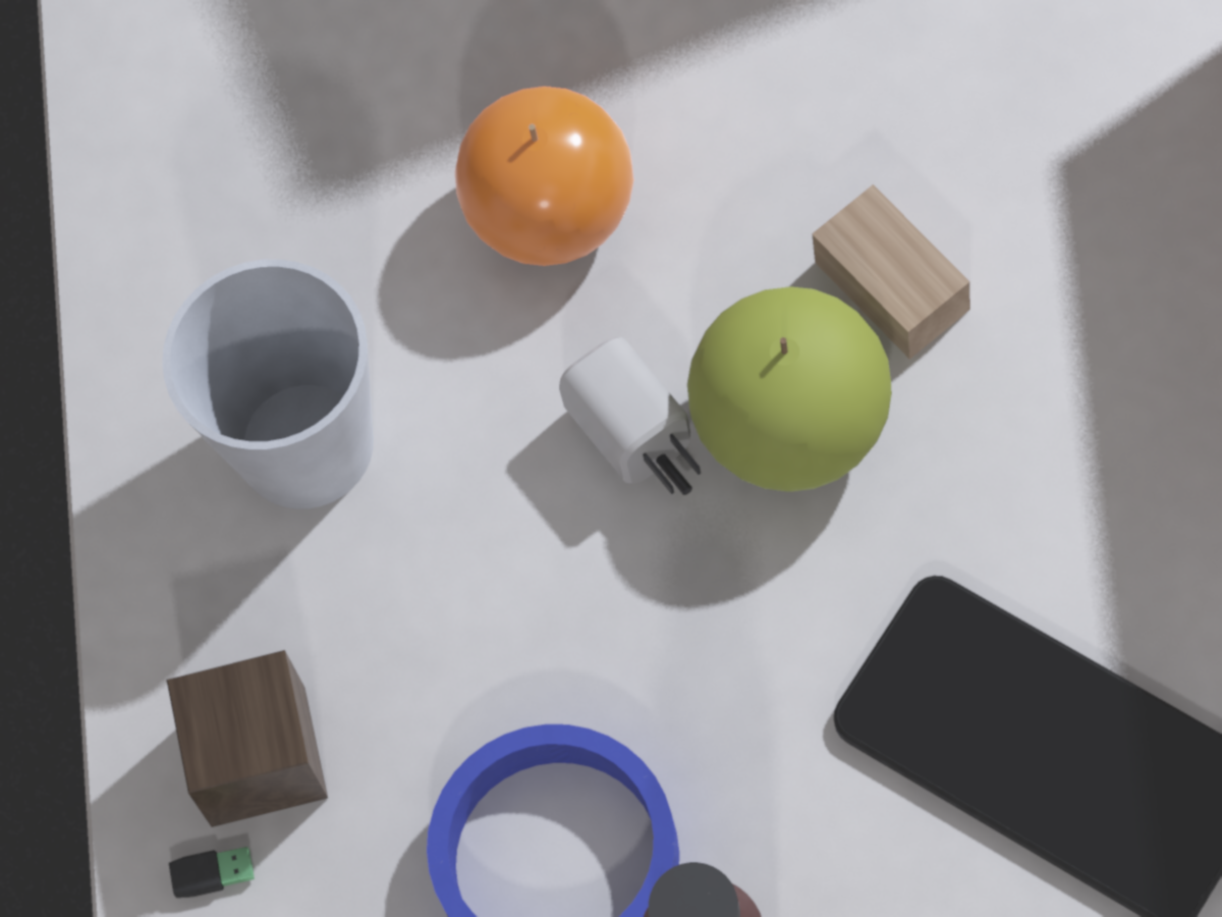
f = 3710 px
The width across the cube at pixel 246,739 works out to 0.05 m.
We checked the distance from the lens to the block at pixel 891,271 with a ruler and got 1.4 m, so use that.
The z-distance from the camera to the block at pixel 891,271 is 1.4 m.
